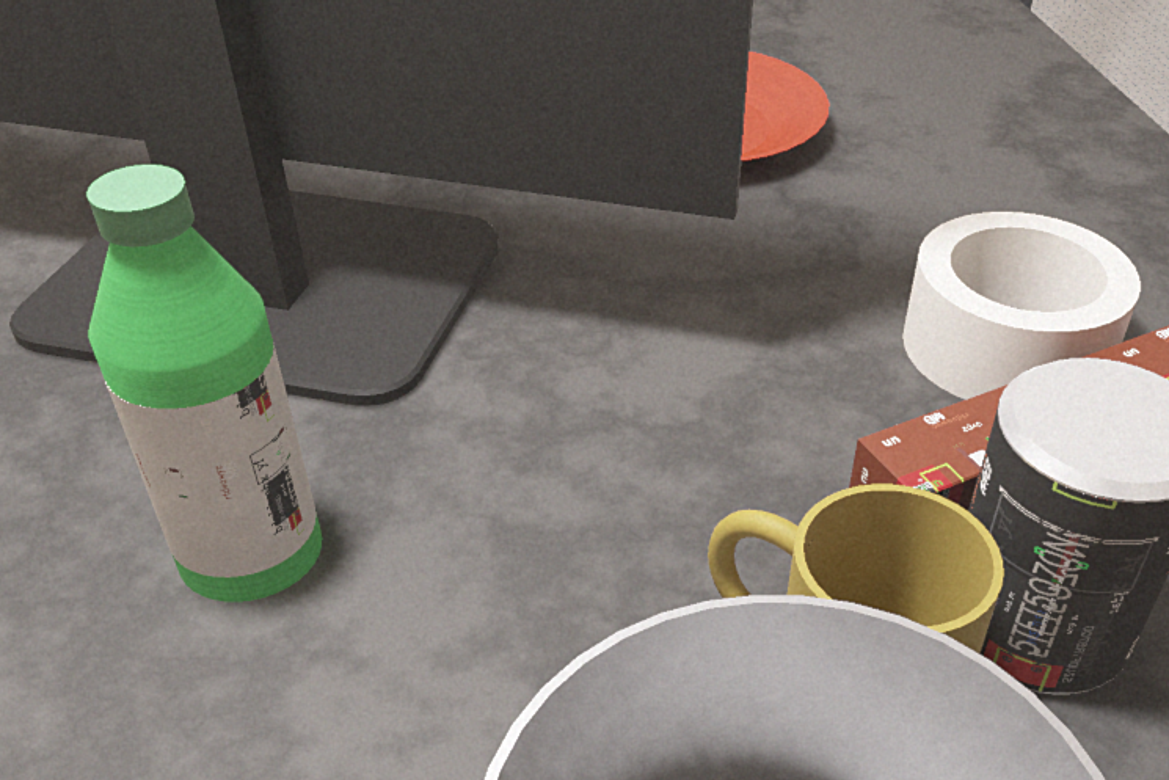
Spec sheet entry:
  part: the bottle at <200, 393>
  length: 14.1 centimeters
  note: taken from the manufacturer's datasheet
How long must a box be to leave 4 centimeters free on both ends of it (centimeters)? 22.1
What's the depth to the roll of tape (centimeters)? 51.3
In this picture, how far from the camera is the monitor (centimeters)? 45
